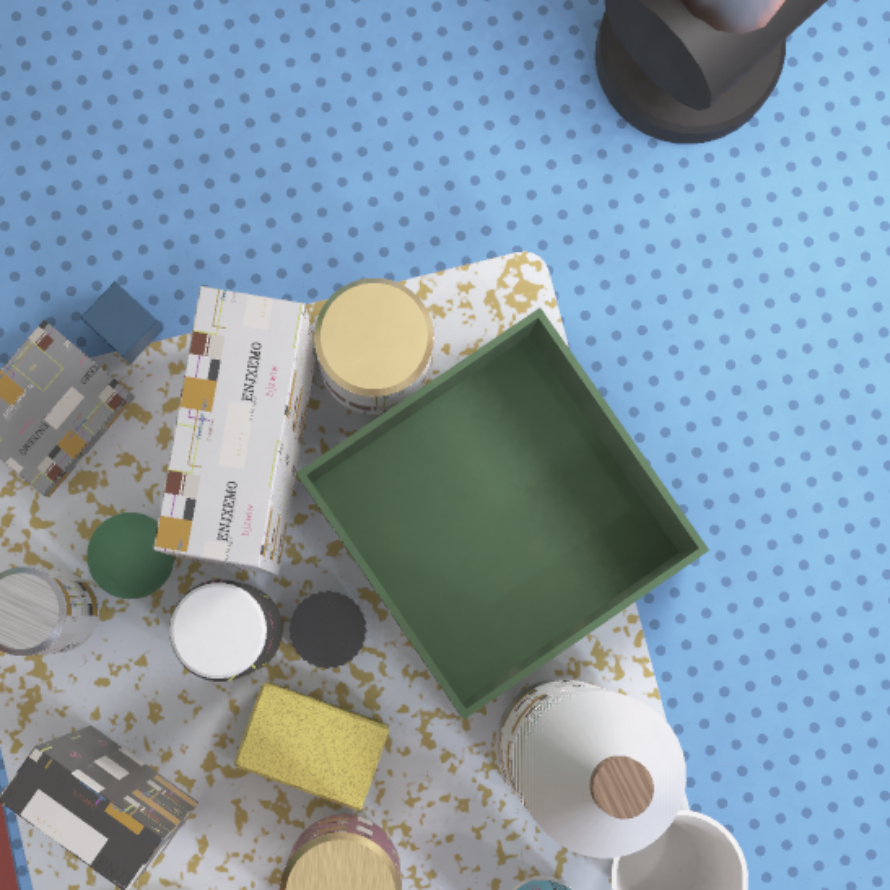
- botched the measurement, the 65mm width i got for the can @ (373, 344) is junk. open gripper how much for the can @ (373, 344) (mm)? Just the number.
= 71
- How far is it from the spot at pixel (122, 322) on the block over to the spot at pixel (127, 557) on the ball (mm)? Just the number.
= 156
